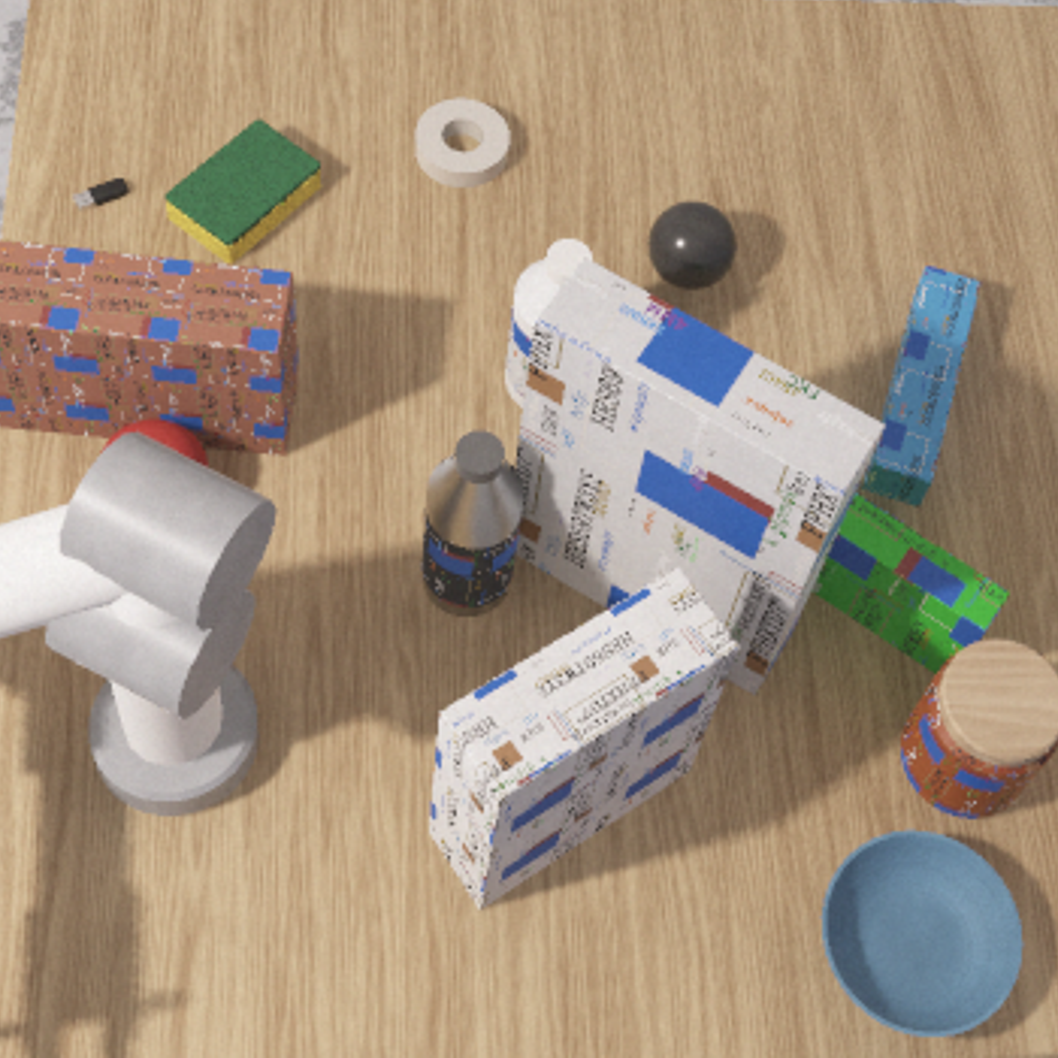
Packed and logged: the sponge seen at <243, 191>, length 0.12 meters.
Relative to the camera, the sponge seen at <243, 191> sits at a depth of 1.704 meters.
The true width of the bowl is 0.145 meters.
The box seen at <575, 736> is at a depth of 1.27 meters.
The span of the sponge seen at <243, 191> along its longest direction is 0.12 meters.
